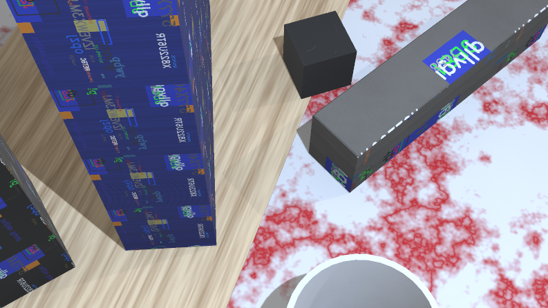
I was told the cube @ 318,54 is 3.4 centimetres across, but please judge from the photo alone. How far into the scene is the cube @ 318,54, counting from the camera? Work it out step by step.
Real size ≈ 4.8 cm
Endpoints: (285, 63), (352, 44)
Apparent size = √((352 - 285)² + (63 - 44)²) = 70 px
Focal length ≈ 680 px
Distance = focal length × real size / apparent size = 680 × 4.8 / 70 = 46.6 cm
